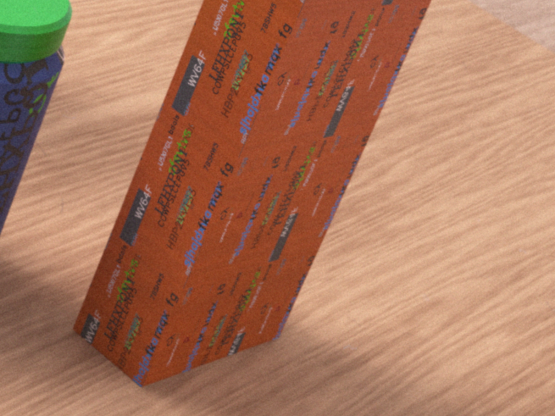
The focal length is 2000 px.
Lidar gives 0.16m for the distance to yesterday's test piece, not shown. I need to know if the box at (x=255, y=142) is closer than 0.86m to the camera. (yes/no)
yes
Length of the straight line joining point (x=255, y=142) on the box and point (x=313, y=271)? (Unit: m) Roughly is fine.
0.18m
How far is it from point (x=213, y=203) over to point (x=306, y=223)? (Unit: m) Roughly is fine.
The distance is about 0.07m.
